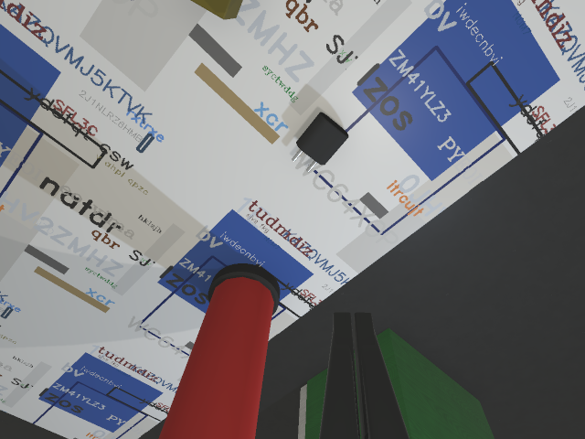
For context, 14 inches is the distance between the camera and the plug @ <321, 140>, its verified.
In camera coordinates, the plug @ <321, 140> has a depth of 14 inches.
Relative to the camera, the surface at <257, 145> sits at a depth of 15.2 inches.
